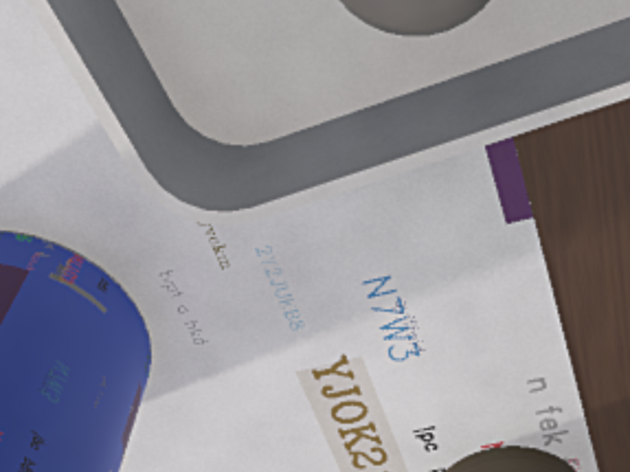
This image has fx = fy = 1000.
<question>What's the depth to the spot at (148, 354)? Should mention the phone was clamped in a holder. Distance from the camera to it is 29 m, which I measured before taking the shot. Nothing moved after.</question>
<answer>That 29 m doesn't fit this picture. I'd estimate 0.282 m.</answer>
